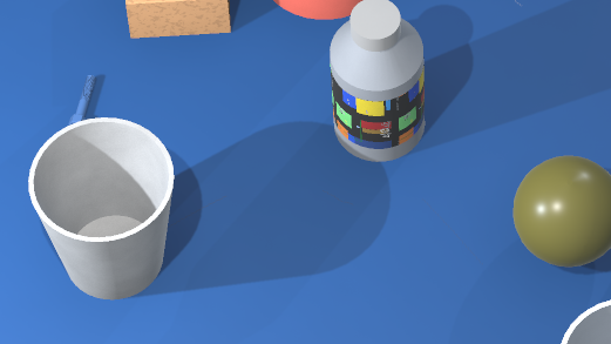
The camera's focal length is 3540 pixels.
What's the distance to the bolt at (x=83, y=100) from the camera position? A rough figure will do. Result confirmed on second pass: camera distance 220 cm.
The camera sees the bolt at (x=83, y=100) at a depth of 220 cm.
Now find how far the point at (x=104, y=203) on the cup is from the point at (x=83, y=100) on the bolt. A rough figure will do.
Going straight from the point at (x=83, y=100) on the bolt to the point at (x=104, y=203) on the cup covers 8 cm.
